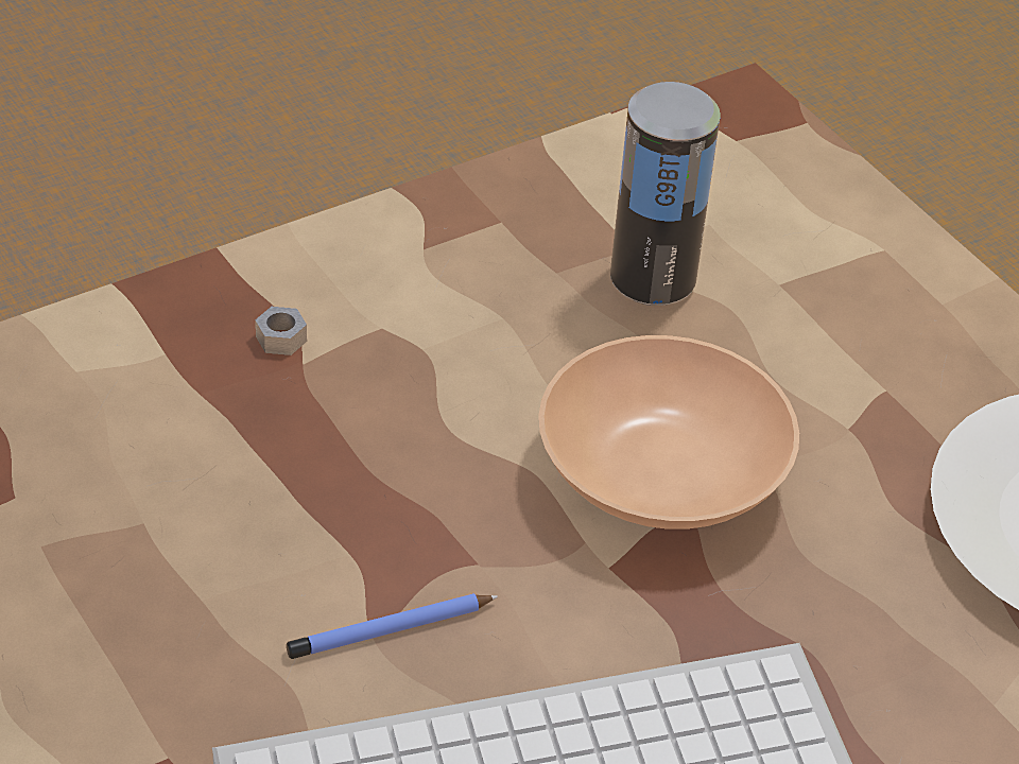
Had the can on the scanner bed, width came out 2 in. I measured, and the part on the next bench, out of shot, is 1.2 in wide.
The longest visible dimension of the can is 5 in.
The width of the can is 2 in.
